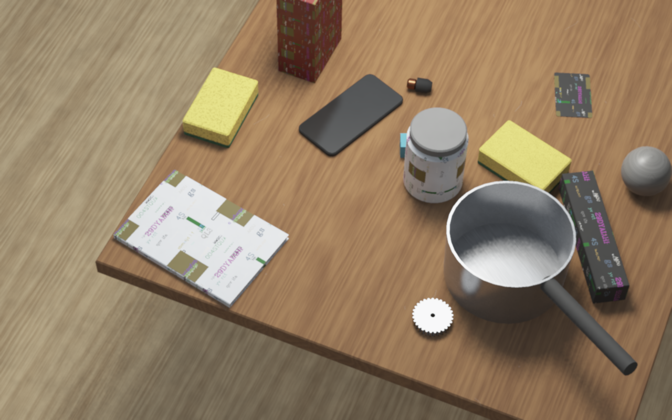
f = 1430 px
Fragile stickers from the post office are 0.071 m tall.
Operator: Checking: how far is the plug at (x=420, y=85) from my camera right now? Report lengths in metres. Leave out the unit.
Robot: 2.13
